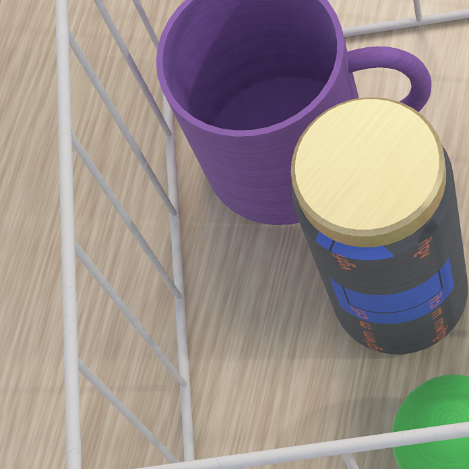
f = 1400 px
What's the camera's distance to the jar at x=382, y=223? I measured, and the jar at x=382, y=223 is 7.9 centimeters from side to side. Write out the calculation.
Actual size ≈ 7.9 cm (as stated)
Edges: (304, 236), (458, 215)
Size in pixels = √((458 - 304)² + (236 - 215)²) = 155 px
Distance = focal length × actual size / size in pixels = 1400 × 7.9 / 155 = 71.4 cm
